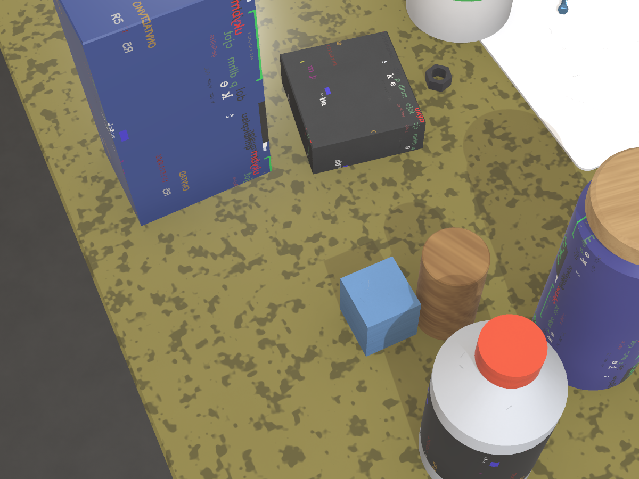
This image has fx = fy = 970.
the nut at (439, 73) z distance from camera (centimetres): 66.5
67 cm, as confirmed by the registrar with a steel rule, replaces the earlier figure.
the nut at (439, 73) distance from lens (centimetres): 67
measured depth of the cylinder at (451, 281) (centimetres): 51.2
